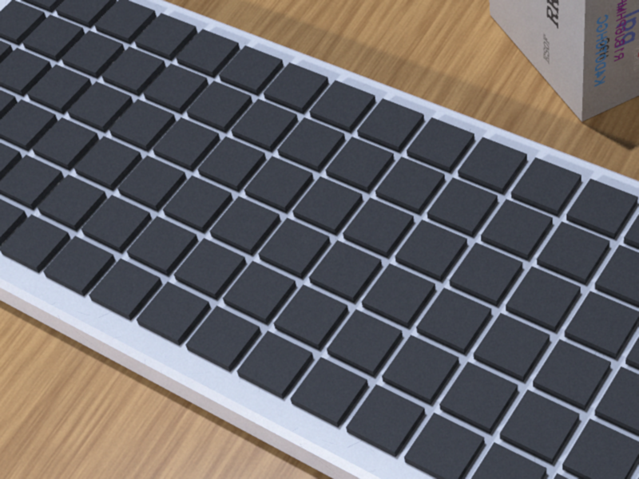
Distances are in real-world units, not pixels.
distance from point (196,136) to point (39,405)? 10.3 centimetres
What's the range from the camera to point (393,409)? 37.9 centimetres
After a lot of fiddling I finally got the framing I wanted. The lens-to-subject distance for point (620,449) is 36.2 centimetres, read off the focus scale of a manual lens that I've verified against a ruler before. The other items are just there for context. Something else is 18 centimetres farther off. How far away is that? 54.2 centimetres
